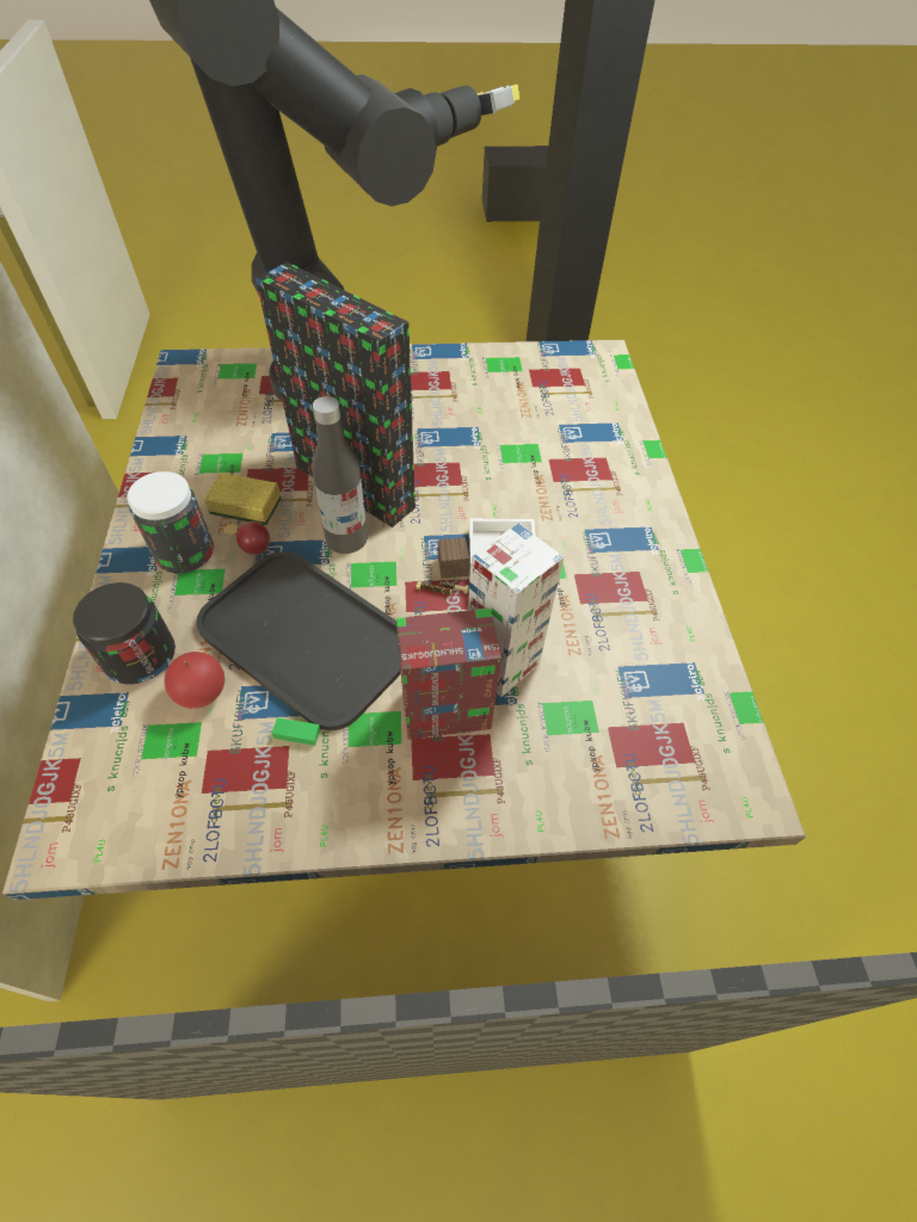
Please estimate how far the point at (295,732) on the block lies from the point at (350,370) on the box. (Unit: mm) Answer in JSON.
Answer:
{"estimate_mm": 431}
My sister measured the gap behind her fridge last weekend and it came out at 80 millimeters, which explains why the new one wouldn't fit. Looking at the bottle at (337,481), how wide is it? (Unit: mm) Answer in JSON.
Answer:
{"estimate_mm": 59}
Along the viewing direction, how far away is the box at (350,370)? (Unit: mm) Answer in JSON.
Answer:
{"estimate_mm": 830}
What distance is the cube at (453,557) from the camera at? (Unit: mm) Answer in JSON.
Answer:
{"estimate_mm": 929}
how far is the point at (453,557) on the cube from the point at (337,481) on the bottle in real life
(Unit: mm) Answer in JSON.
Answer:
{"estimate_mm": 181}
